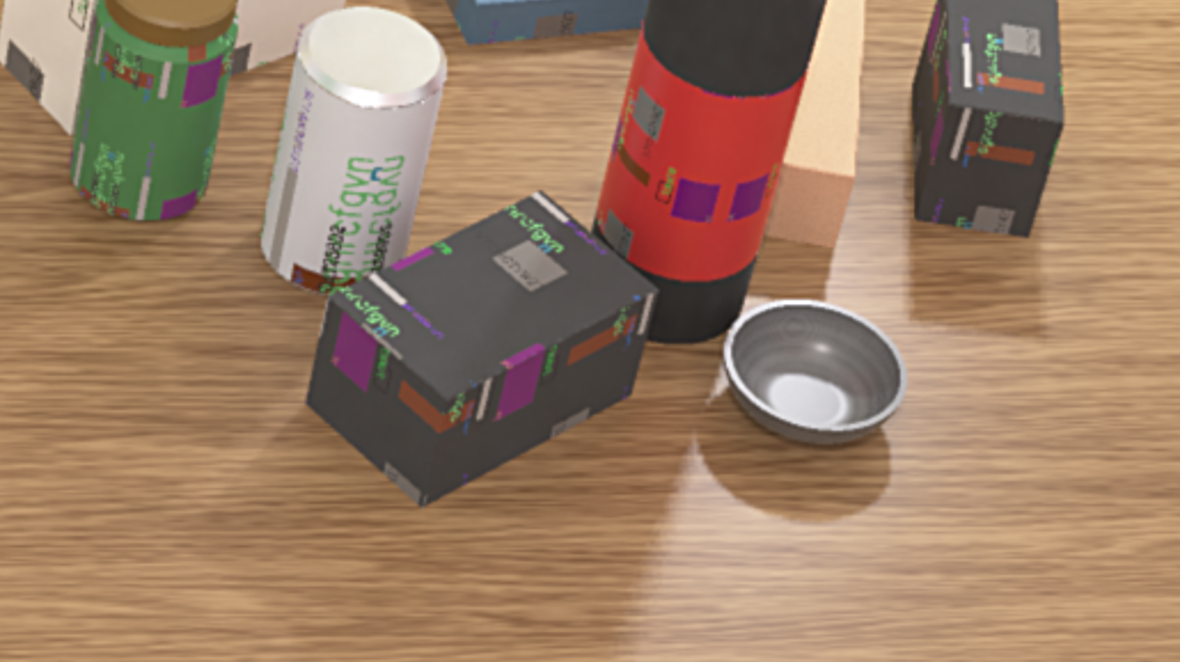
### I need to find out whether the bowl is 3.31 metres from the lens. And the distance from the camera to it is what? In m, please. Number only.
2.61

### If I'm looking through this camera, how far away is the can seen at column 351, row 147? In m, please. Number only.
2.52

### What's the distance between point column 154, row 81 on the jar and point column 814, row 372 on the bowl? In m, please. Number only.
0.33

